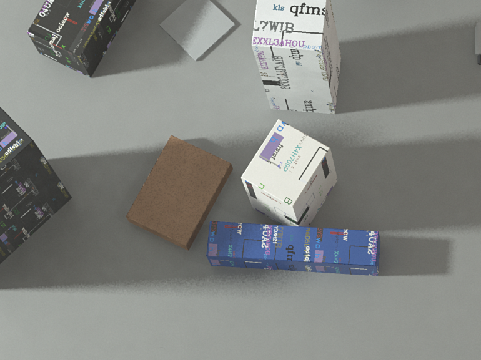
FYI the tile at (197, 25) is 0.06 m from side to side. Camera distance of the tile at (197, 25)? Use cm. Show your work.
Real span ≈ 6.0 cm (from the question)
Opposite edges: (177, 43), (216, 7)
Span in pixels = √((216 − 177)² + (43 − 7)²) = 53 px
Focal length ≈ 2090 px
Distance = focal length × real span / span in pixels = 2090 × 6.0 / 53 = 236.6 cm
